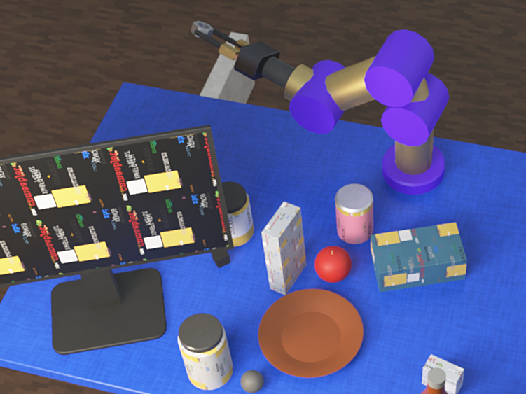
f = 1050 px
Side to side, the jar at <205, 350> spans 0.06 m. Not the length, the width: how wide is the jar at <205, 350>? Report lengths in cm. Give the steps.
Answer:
True span ~ 6.0 cm (as stated)
There's nothing to calculate: the width is 6.0 cm.
